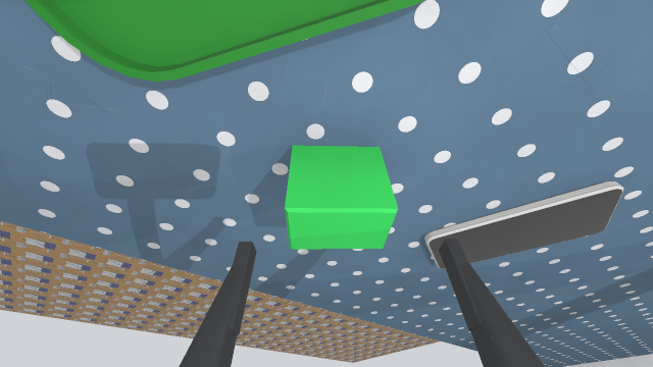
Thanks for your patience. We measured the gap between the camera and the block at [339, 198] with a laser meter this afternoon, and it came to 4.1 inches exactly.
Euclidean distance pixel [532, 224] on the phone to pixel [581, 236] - 2 inches
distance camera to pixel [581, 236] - 7.5 inches
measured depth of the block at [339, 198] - 4.1 inches
